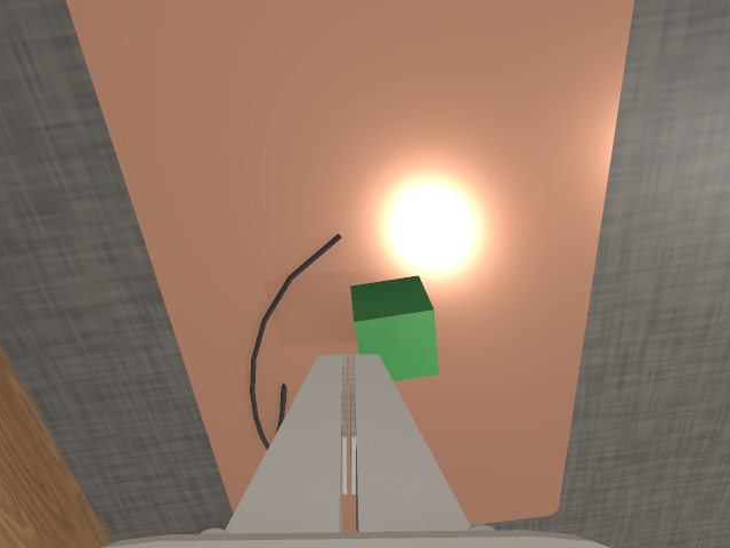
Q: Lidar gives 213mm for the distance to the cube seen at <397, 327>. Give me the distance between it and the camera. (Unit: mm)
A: You said it's 213mm.
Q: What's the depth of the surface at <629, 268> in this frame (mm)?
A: That's 256mm.
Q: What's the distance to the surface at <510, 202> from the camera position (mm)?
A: It's 232mm away.
